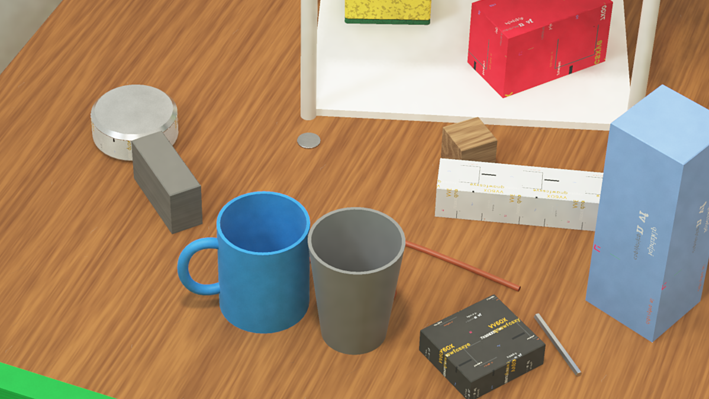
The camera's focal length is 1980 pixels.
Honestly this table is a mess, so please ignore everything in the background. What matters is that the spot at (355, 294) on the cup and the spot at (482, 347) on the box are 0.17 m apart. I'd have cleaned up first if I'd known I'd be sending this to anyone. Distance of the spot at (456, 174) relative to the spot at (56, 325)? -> 0.54 m
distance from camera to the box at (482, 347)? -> 2.33 m.
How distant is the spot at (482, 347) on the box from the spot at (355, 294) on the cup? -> I'll go with the given 0.17 m.
